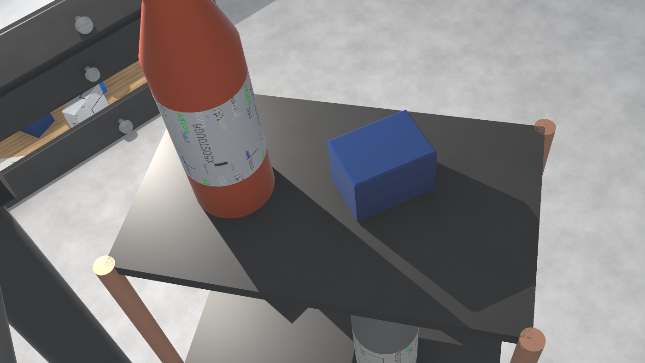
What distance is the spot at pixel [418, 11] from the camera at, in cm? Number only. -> 155.7
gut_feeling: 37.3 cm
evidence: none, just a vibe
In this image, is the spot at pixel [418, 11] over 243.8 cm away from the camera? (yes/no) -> No
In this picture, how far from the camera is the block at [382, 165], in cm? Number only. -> 45.6
